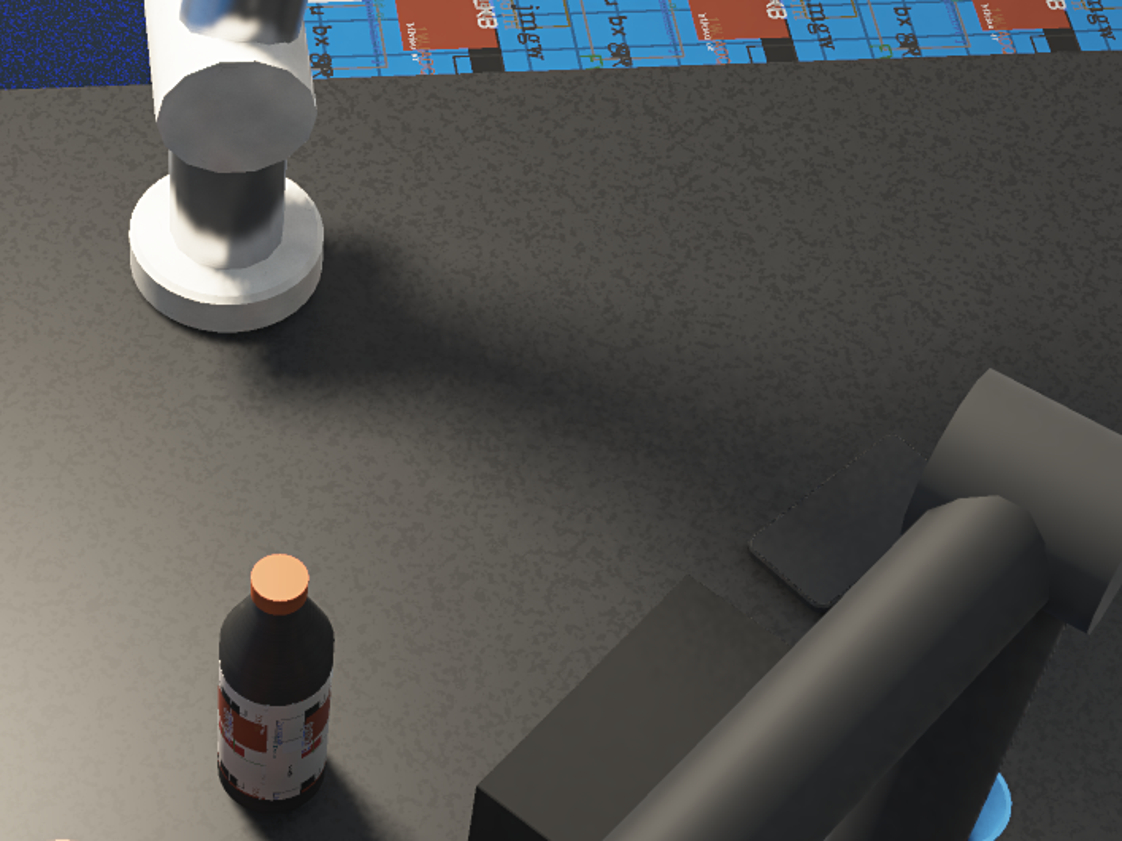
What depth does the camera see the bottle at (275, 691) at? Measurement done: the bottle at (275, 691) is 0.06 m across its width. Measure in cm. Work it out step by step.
Real size = 6.0 cm (as stated)
Edge pixels: (220, 682), (331, 685)
Size in pixels = √((331 − 220)² + (685 − 682)²) = 111 px
Focal length ≈ 2820 px
Depth = focal length × real size / size in pixels = 2820 × 6.0 / 111 = 152.4 cm
